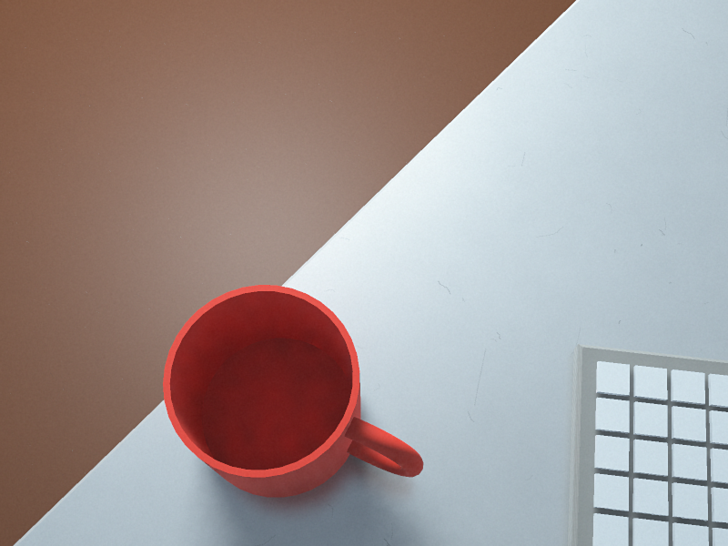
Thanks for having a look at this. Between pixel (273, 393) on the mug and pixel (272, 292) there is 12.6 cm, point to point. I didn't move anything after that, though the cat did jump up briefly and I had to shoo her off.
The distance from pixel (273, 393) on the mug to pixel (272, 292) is 12.6 cm.
